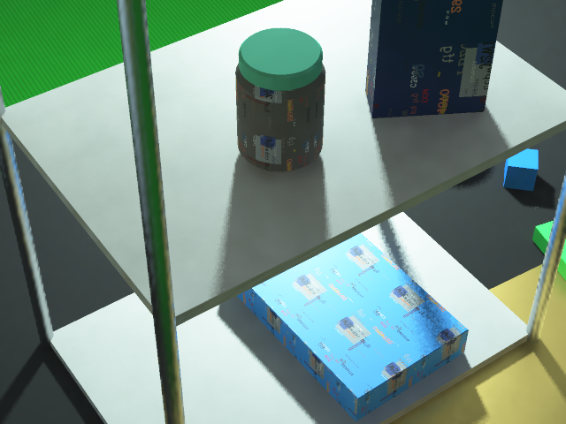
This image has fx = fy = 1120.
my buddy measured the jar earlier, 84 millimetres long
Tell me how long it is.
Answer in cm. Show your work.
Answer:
Real span = 8.4 cm (from the question)
No estimate is needed, so the answer is 8.4 cm.
